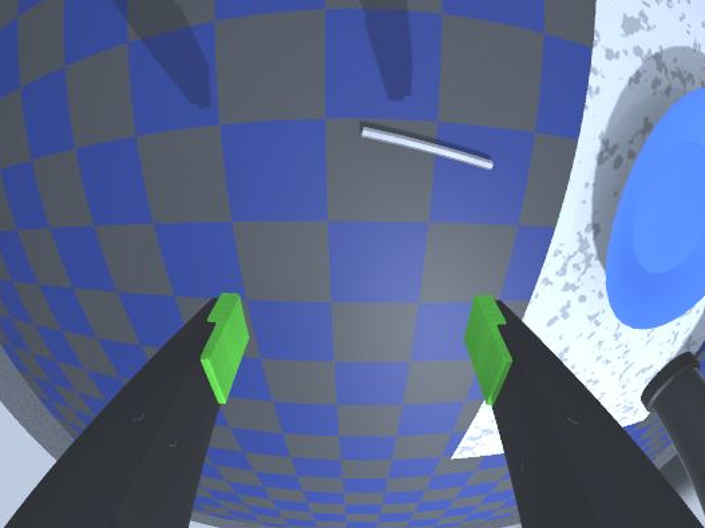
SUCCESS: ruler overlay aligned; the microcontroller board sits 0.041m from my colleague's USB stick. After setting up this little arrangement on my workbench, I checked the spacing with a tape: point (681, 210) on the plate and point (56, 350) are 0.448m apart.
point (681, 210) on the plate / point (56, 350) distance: 0.448m.
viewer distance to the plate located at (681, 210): 0.121m.
